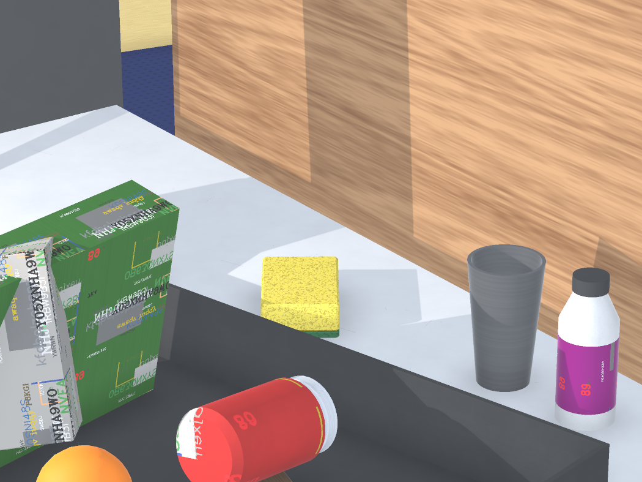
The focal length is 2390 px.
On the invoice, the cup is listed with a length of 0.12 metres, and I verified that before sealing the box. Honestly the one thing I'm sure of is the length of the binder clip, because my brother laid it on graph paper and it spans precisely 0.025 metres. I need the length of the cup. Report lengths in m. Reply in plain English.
It's 0.12 metres.
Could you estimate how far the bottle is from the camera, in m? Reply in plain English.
1.86 metres from the camera.
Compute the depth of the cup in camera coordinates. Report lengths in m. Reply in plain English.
That's 1.92 metres.
